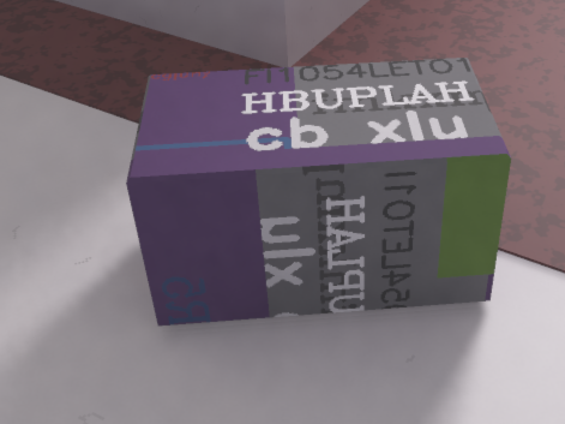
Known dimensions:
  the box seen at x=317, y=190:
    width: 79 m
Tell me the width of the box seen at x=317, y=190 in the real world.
That 79 m doesn't fit this picture. I'd estimate 79 mm.
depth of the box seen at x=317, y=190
163 mm
